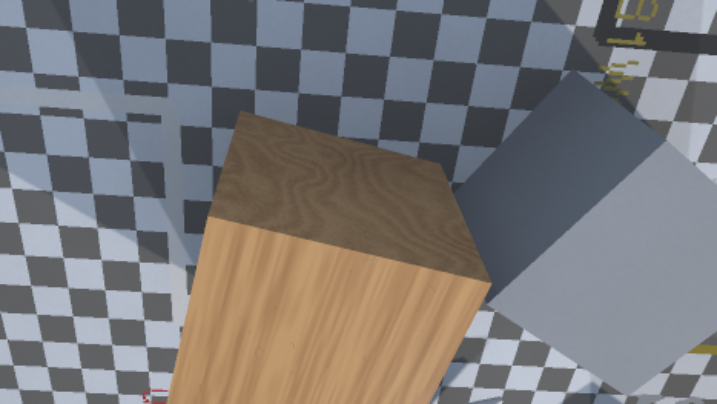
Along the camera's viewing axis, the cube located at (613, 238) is 3.9 in out.
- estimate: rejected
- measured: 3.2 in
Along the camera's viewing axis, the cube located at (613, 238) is 3.2 in out.
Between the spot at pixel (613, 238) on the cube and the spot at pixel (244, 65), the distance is 2.4 in.
